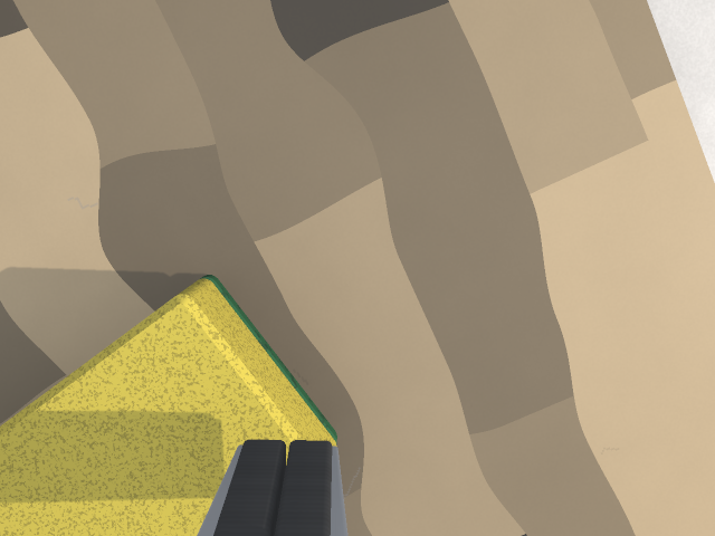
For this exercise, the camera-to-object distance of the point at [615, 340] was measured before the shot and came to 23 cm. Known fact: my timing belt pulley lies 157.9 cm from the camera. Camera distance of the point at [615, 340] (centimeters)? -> 23 cm
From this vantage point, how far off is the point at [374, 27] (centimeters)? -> 21.4 cm
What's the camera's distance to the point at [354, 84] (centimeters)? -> 21.6 cm
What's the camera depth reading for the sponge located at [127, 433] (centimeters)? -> 19.2 cm
